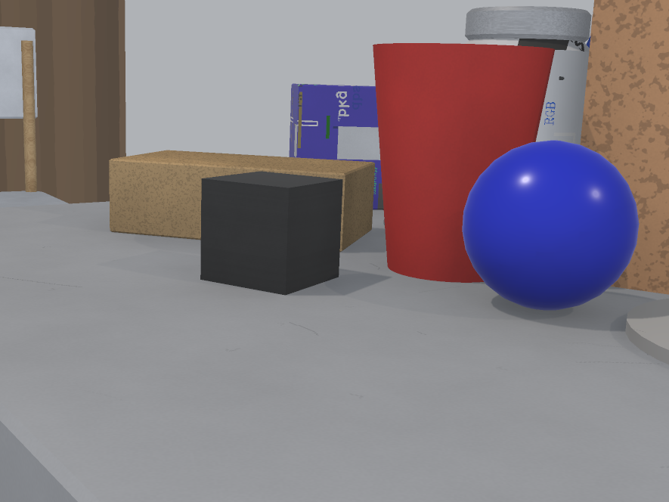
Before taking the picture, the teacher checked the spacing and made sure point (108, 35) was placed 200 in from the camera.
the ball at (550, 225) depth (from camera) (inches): 11.1
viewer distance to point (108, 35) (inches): 200
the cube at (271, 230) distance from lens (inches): 12.4
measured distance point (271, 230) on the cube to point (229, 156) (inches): 5.8
